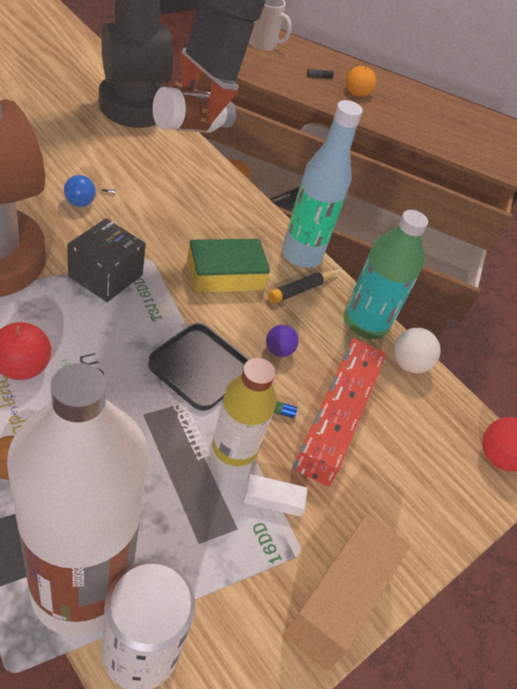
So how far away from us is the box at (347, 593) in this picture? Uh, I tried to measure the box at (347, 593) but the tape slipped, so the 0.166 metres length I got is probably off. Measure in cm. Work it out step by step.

Physical size ≈ 13.5 cm
Endpoints: (307, 654), (391, 530)
Size in the image = √((391 - 307)² + (654 - 530)²) = 150 px
Focal length ≈ 680 px
Depth = focal length · physical size / size in the image = 680 · 13.5 / 150 = 61.2 cm
